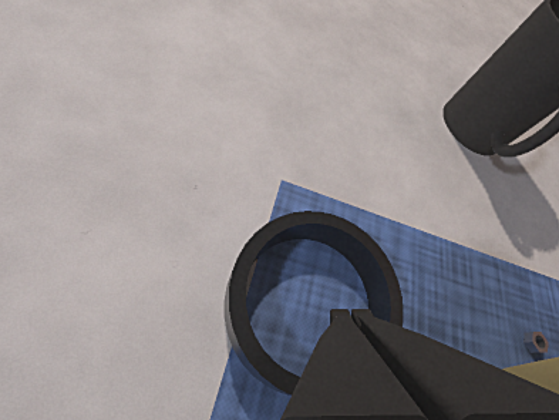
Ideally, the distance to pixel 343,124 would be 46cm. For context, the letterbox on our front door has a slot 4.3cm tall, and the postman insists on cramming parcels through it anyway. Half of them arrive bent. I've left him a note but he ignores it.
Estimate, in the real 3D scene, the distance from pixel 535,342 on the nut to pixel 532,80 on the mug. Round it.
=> 18cm
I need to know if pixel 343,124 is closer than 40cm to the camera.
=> Yes
